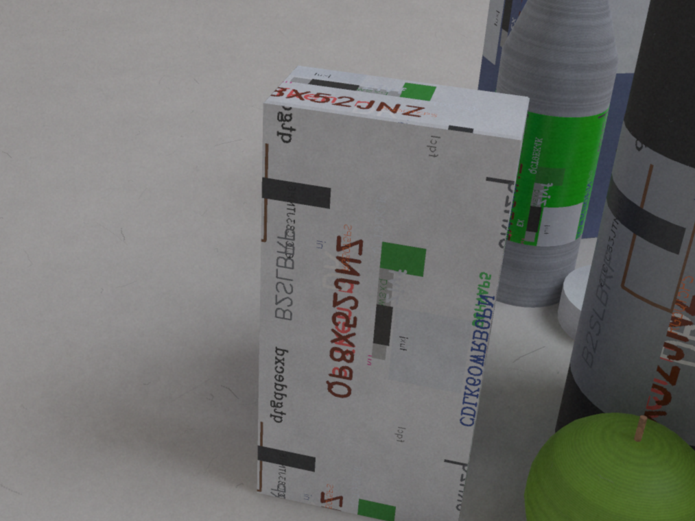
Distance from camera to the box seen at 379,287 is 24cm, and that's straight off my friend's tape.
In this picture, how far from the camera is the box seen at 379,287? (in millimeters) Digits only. 240
